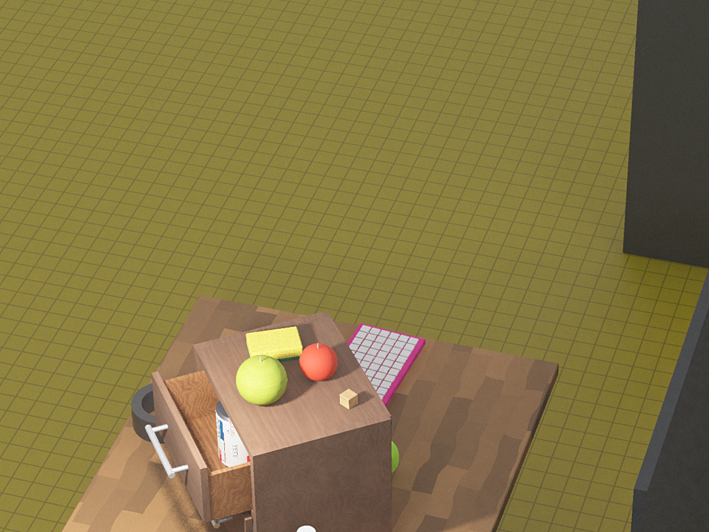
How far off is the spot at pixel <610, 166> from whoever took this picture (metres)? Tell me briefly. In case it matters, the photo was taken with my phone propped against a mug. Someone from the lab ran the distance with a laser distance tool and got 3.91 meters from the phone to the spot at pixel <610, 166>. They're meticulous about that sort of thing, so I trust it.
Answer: The camera is 3.91 meters from the spot at pixel <610, 166>.
